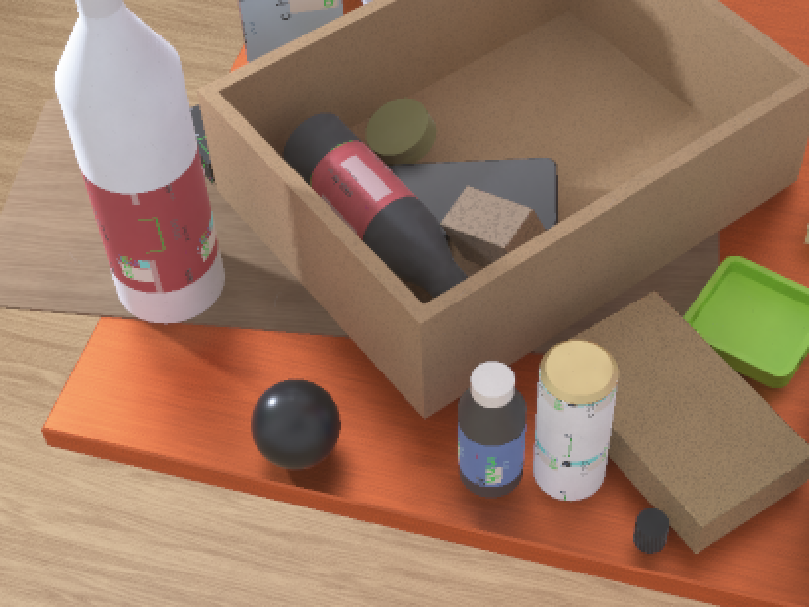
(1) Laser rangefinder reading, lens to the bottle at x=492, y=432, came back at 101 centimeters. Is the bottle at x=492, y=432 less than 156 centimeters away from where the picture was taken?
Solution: yep
